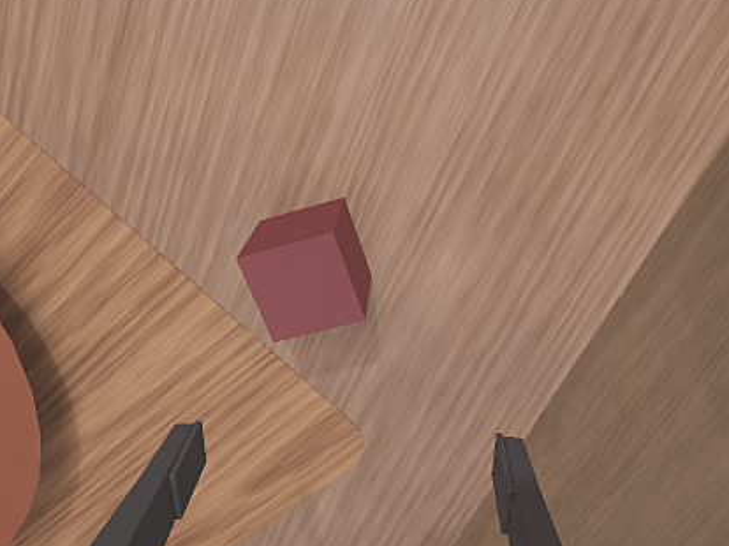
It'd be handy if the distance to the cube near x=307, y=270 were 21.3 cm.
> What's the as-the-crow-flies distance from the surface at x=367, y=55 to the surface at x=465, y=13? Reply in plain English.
About 3 cm apart.
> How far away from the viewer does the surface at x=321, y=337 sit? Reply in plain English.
21.7 cm from the camera.
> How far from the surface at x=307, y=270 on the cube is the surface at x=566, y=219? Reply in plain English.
Close to 8.5 cm.
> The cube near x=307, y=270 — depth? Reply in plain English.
17.2 cm or so.
